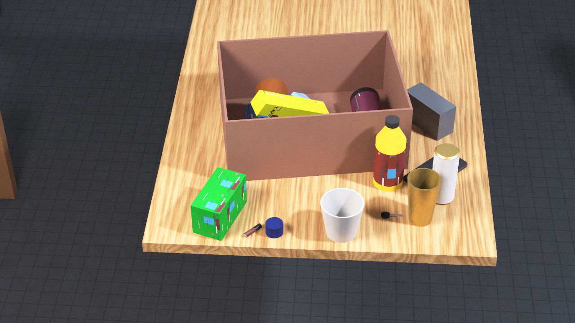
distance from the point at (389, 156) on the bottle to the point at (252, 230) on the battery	0.33 meters
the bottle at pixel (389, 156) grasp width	0.06 meters
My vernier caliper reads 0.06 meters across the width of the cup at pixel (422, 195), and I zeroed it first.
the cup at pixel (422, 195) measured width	0.06 meters
